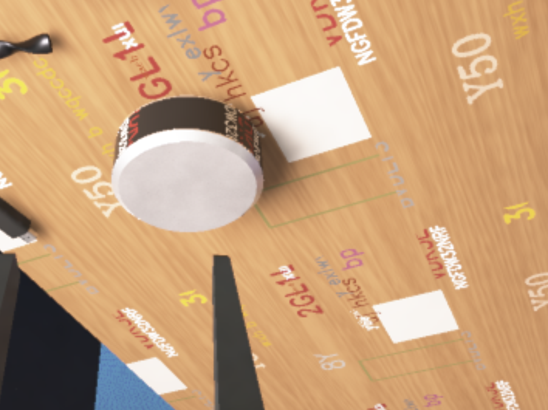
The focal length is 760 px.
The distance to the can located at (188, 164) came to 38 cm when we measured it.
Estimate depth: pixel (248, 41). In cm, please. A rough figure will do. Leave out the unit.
36
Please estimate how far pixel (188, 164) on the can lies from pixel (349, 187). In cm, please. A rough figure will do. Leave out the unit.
11
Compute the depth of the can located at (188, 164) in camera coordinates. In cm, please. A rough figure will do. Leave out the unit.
38
